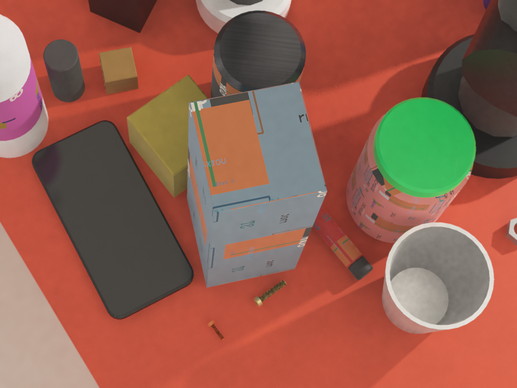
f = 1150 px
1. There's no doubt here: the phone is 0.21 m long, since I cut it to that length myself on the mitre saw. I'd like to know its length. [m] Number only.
0.21
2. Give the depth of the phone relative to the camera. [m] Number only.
1.246
